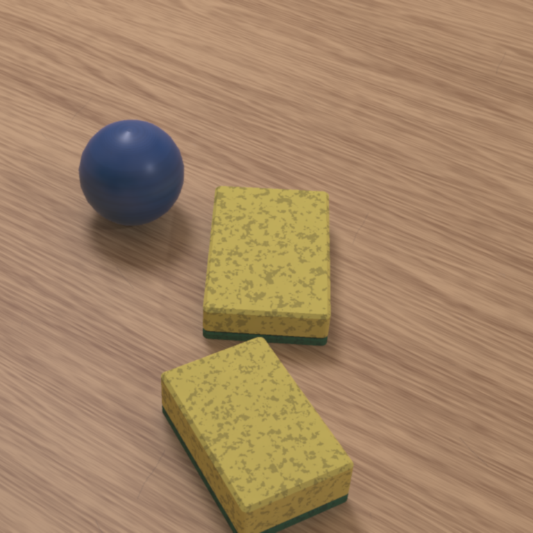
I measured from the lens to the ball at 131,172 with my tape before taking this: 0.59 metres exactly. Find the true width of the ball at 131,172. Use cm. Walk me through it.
Depth ~ 59.0 cm (as stated)
Edges: (78, 172), (184, 172)
Size in the image = 184 - 78 = 106 px
Focal length ~ 1060 px
True size = depth * size in the image / focal length = 59.0 * 106 / 1060 = 5.9 cm
